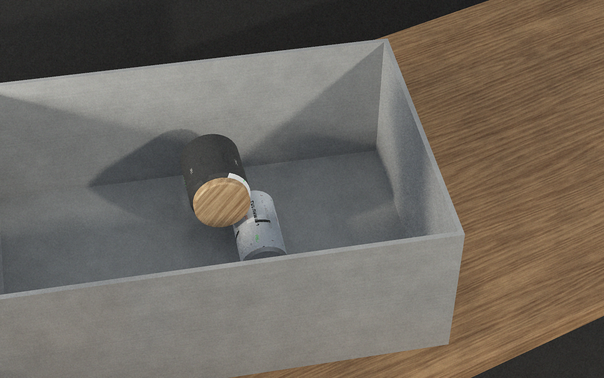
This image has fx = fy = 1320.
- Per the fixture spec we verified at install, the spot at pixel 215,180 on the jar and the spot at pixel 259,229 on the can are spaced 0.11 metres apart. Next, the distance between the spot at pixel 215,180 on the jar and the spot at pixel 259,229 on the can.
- I'll go with the given 0.11 metres.
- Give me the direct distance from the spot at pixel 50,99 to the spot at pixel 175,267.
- Straight line: 0.34 metres.
